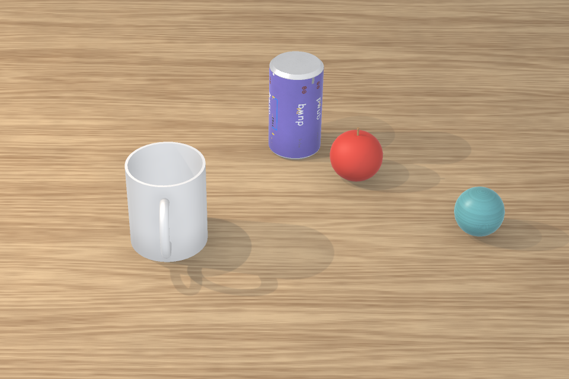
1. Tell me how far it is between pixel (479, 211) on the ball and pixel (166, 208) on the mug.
34.7 centimetres
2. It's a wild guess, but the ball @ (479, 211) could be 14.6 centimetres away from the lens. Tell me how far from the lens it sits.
121.3 centimetres
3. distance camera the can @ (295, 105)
131.9 centimetres
